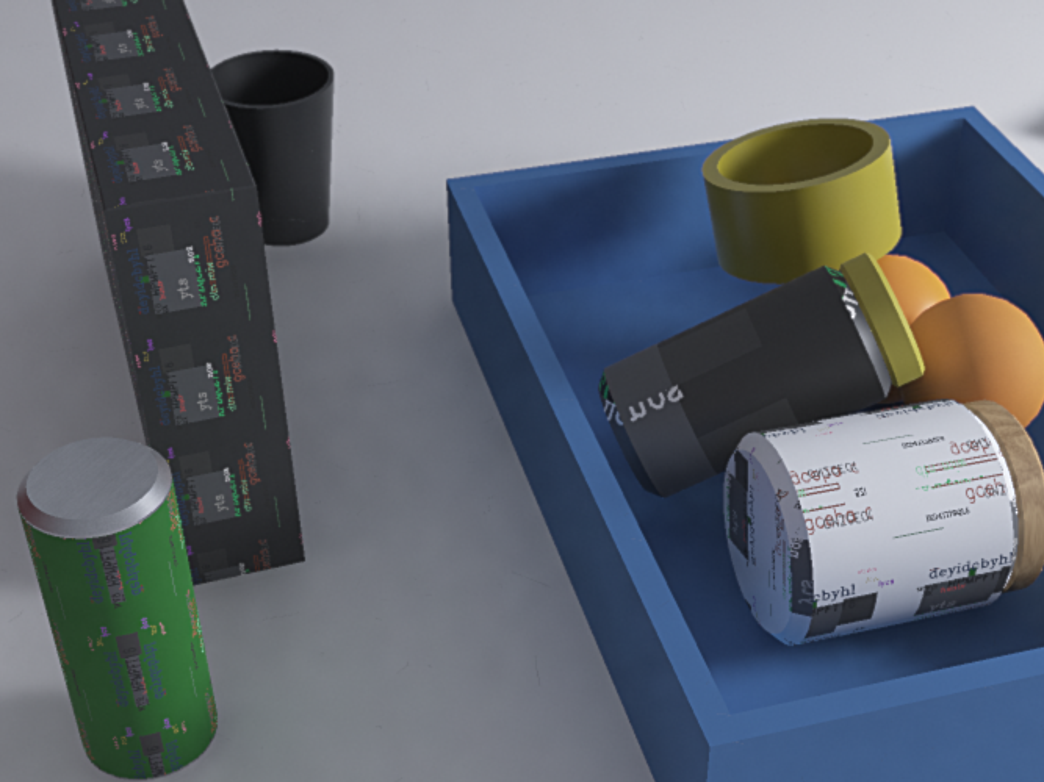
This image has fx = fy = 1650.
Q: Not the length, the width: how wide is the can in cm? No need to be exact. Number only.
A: 5
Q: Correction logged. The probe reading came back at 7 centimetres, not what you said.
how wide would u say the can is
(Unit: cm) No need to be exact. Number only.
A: 7
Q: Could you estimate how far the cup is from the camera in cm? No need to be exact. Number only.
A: 123
